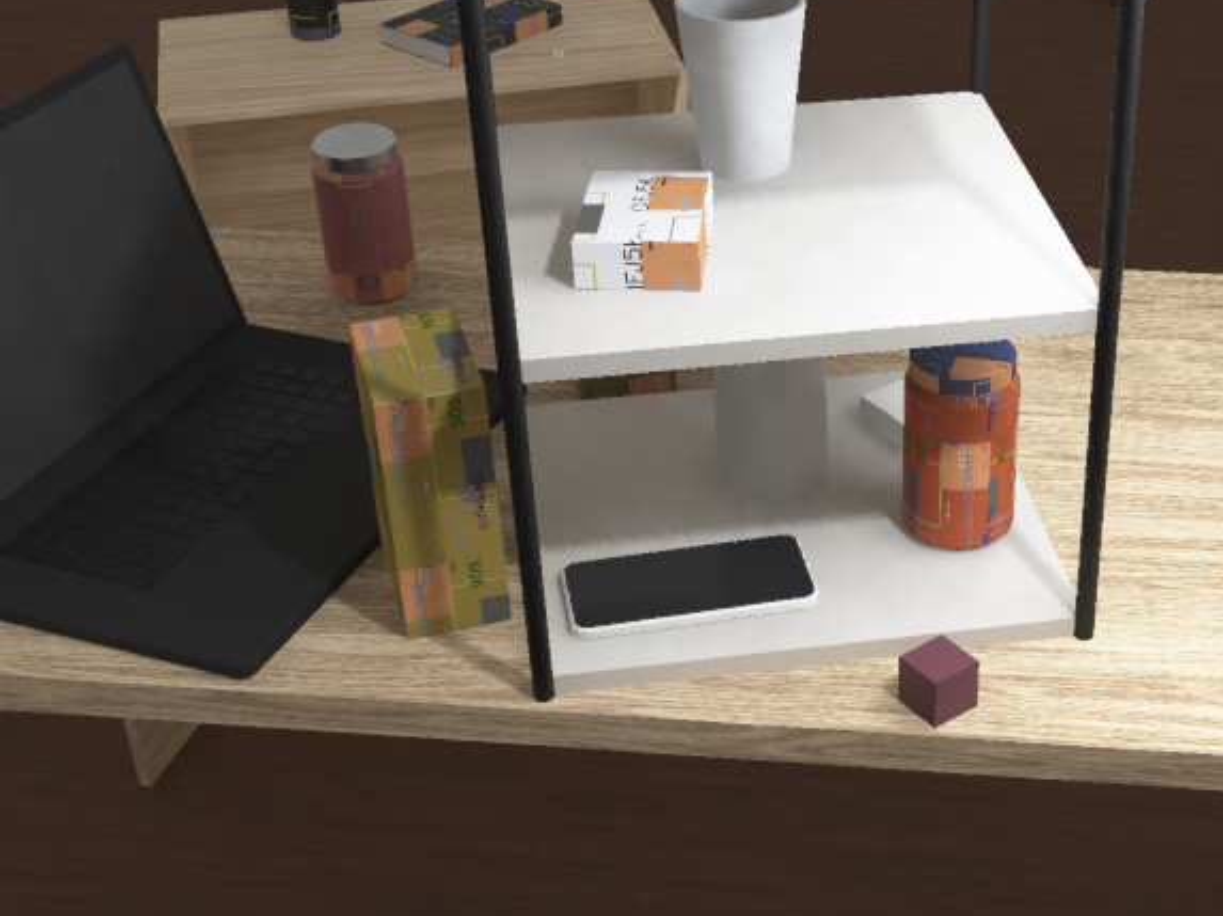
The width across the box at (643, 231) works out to 73 millimetres.
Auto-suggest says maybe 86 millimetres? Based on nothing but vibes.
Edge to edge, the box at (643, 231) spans 73 millimetres.
